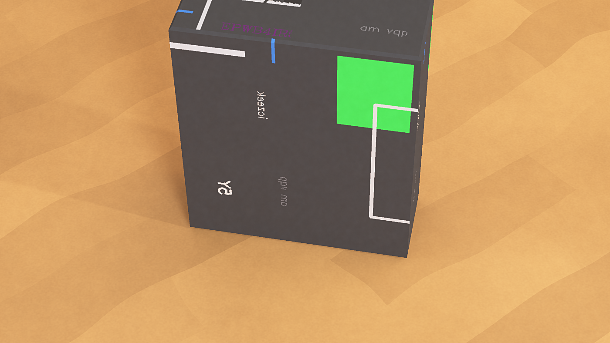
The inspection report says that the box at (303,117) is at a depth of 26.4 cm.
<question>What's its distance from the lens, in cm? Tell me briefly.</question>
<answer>26.4 cm, going by the figure you gave.</answer>
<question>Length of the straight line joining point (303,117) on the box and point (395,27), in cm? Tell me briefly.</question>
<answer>I get 2.7 cm.</answer>
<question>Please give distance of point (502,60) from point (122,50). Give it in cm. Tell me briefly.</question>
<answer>10 cm</answer>
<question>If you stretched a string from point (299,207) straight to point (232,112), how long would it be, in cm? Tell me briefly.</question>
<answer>I get 3 cm.</answer>
